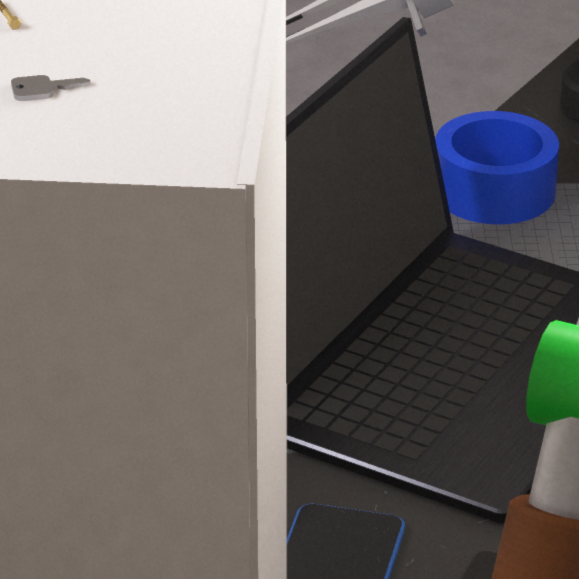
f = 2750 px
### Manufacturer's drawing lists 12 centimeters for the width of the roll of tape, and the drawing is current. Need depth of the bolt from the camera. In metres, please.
1.85 metres.

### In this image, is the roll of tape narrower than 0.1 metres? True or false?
False.

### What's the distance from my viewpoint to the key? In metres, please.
1.78 metres.

